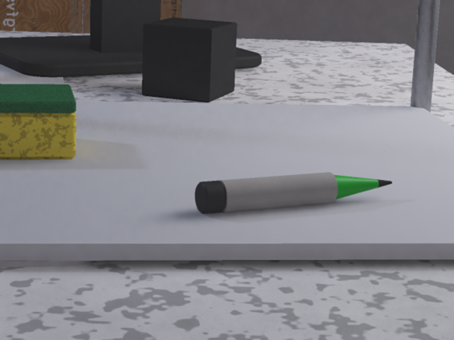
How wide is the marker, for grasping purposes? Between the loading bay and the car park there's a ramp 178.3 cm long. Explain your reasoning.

Distance from the camera: about 51.1 cm
Edges: (292, 175), (294, 205)
Size in the image = sqrt((294 - 292)^2 + (205 - 175)^2) = 30 px
Focal length: about 1130 px
Physical size = distance from the camera * size in the image / focal length = 51.1 * 30 / 1130 = 1.4 cm
